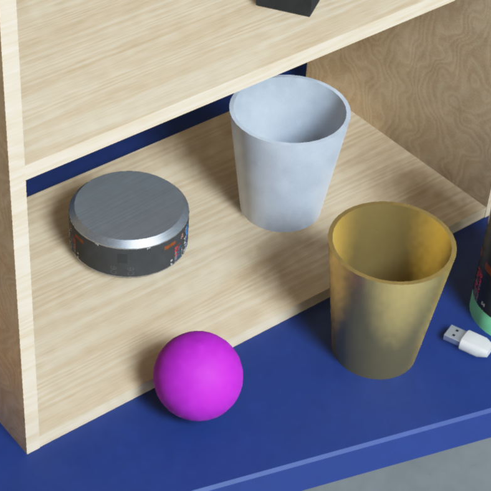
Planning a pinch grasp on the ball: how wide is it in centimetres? 5.5 cm
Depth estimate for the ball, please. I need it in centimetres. 86.7 cm
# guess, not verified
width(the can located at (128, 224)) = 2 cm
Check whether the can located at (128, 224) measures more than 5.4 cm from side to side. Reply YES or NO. YES
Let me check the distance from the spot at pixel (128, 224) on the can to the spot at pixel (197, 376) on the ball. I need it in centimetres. 15.4 cm
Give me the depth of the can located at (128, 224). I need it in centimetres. 98.2 cm
